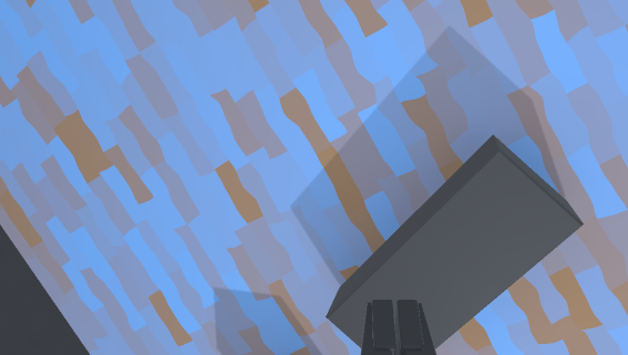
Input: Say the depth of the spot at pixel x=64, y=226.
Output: 24.6 cm
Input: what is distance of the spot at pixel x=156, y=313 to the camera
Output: 24.5 cm
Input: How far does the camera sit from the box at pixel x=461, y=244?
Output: 16.7 cm
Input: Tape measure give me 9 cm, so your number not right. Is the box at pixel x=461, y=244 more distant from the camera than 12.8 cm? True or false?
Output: False
